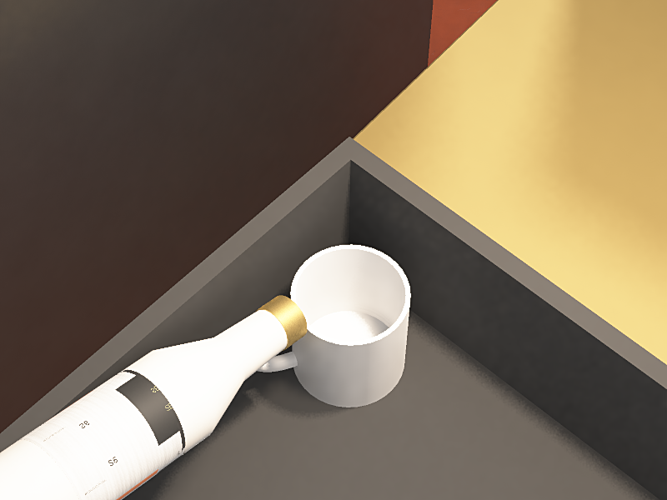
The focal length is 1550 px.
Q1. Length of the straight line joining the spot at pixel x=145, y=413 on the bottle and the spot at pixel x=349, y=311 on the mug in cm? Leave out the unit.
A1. 23.2

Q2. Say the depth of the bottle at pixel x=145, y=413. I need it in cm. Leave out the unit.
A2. 86.4

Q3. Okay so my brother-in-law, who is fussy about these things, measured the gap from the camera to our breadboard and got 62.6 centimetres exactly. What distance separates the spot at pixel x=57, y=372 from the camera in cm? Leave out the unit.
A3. 134.9

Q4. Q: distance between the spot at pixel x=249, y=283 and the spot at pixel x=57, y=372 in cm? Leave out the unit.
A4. 41.9

